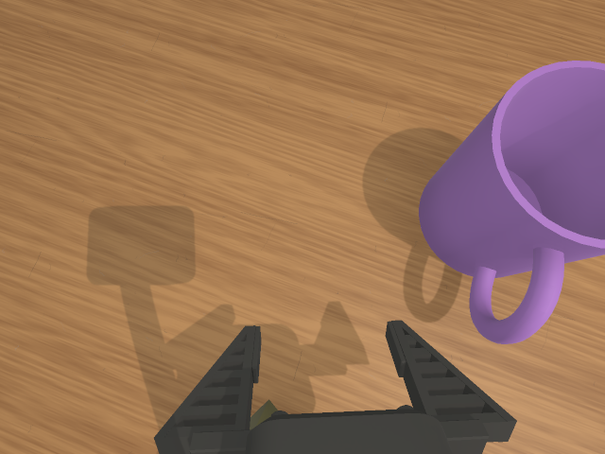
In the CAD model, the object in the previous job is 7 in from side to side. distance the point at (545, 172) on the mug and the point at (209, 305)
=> roughly 8 in
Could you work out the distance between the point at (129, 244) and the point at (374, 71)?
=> roughly 7.6 in
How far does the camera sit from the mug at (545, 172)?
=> roughly 8 in
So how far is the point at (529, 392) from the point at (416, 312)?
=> roughly 2.8 in
